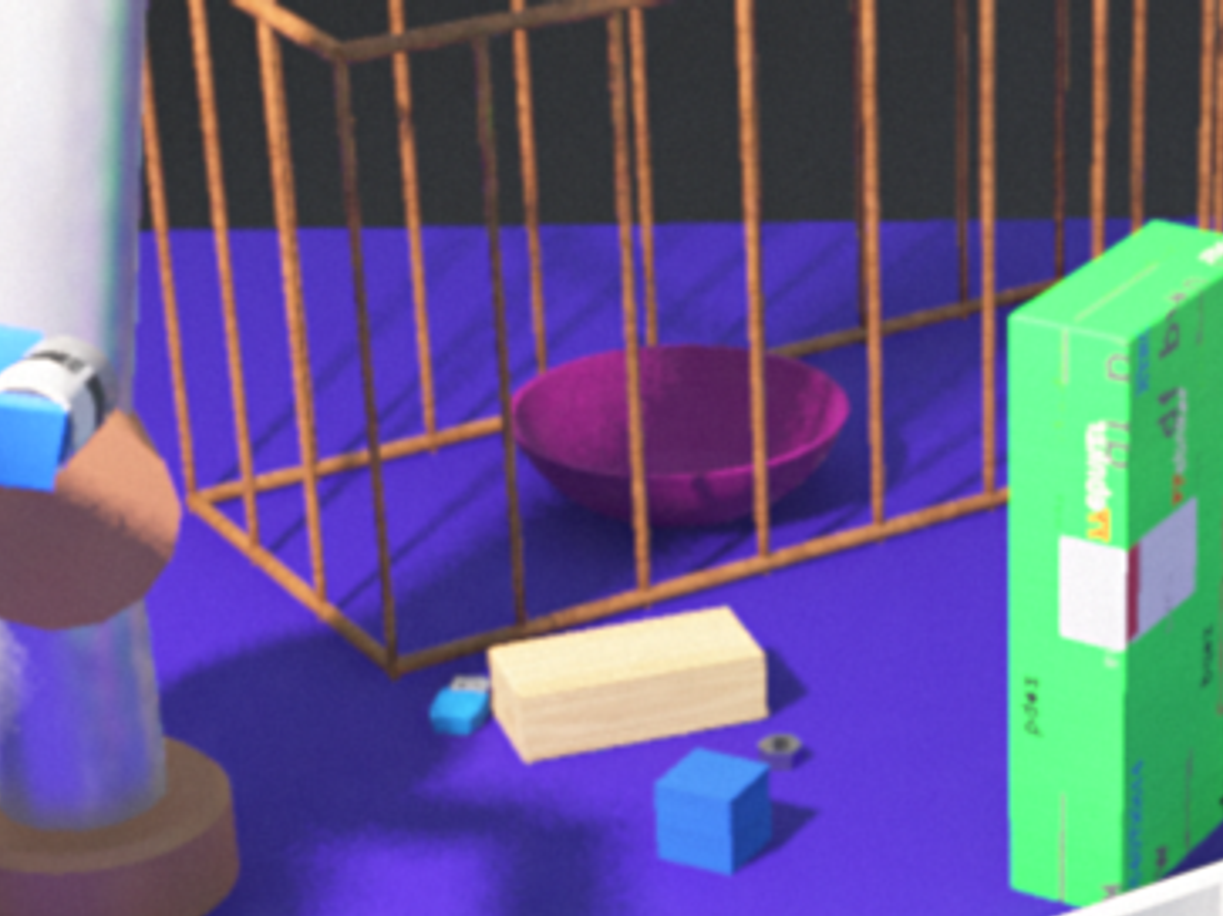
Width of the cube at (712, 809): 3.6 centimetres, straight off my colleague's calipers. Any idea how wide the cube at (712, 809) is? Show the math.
Real span = 3.6 cm (given)
So the width is 3.6 cm.
